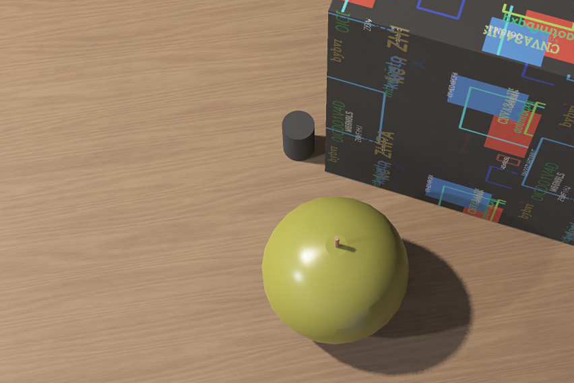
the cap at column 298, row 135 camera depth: 60.7 cm
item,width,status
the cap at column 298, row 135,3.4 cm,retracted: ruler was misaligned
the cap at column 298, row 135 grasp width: 1.8 cm
